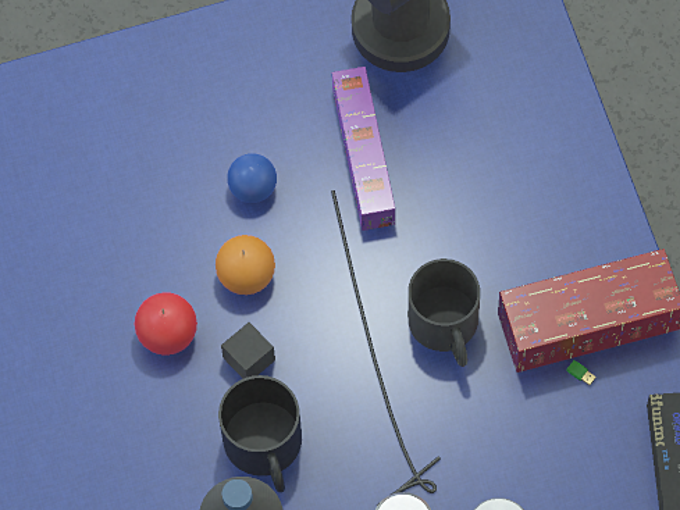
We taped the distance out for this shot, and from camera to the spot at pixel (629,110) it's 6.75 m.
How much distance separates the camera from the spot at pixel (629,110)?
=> 6.75 m.
